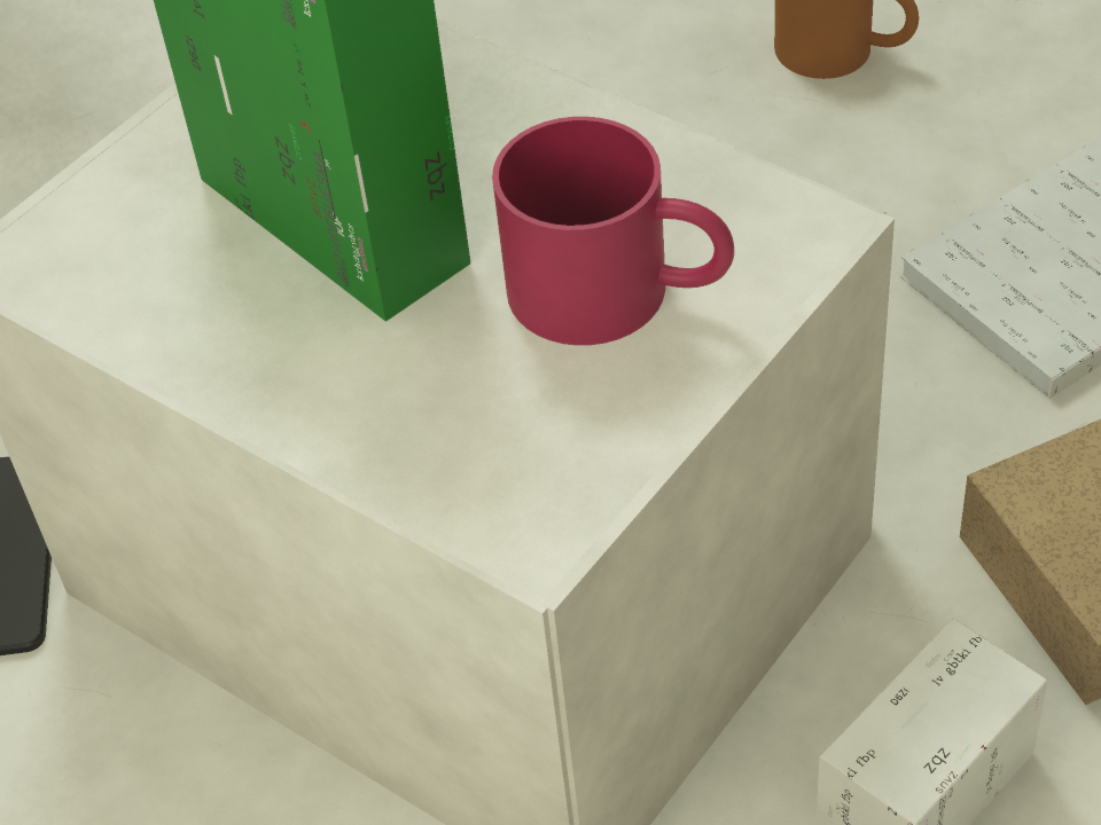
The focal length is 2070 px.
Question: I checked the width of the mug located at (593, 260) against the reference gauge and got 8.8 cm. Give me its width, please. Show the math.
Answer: Physical size ≈ 8.8 cm (your figure)
There's nothing to calculate: the width is 8.8 cm.
